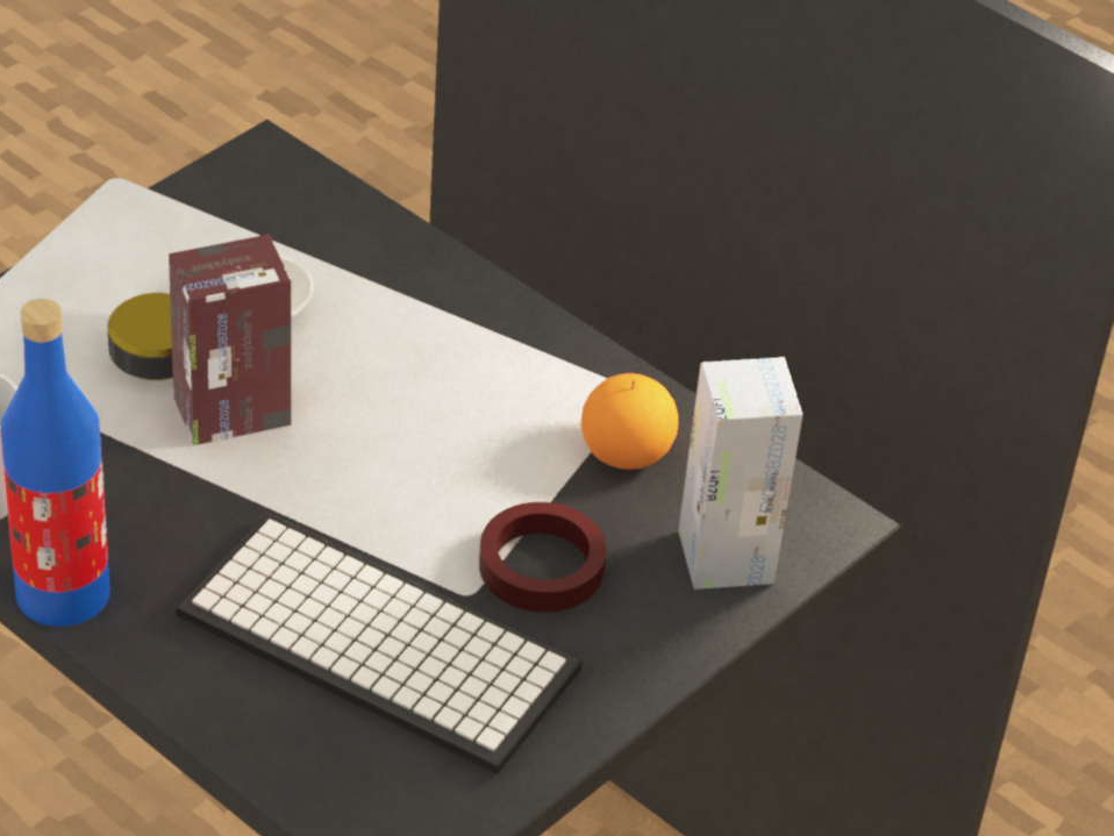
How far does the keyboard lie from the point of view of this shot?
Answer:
2.31 m.
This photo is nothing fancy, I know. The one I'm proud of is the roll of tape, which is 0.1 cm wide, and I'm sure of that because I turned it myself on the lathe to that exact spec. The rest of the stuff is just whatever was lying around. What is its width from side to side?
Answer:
0.1 cm can't be right. It looks like about 0.1 m.
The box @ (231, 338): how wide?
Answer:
0.1 m.
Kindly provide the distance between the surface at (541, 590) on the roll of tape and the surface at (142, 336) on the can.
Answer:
0.44 m.
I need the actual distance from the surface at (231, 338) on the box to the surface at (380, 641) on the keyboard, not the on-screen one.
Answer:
0.29 m.
